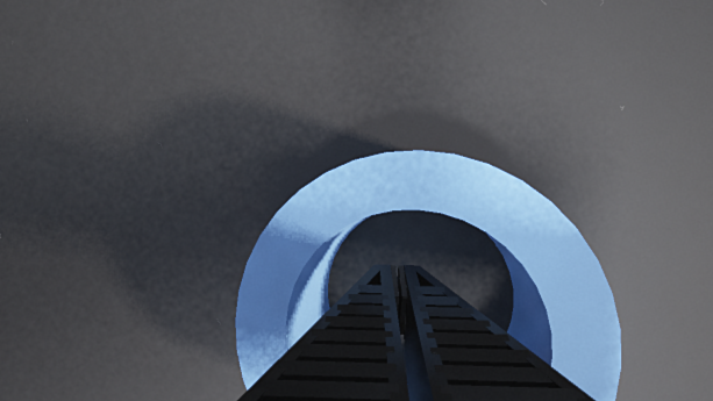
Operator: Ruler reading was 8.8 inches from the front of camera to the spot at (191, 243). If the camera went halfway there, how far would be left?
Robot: 4.4 inches.
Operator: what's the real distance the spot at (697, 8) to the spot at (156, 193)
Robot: Approx. 11.5 inches.
